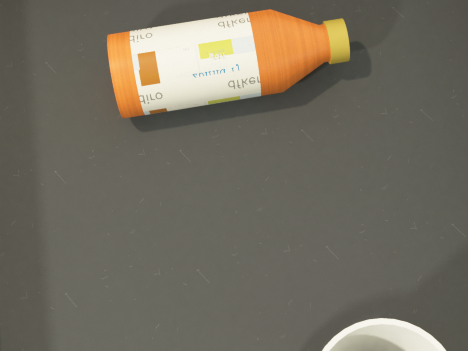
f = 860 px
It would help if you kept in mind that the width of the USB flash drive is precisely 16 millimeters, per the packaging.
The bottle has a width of 56 millimeters.
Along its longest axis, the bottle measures 159 millimeters.
